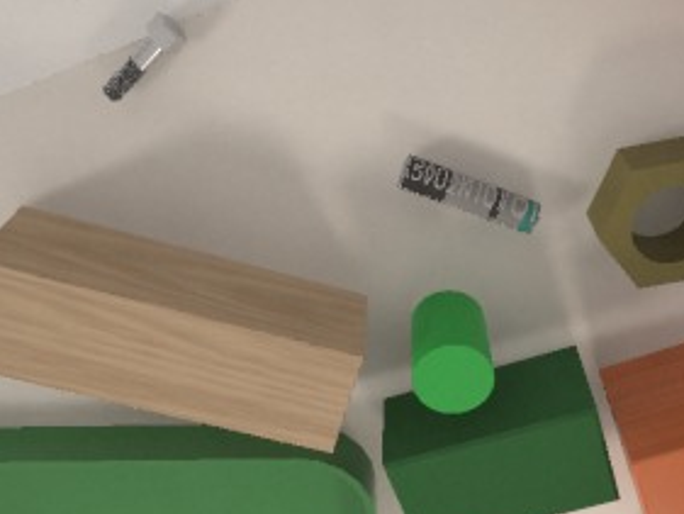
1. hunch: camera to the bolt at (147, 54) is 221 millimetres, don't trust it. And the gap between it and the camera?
264 millimetres
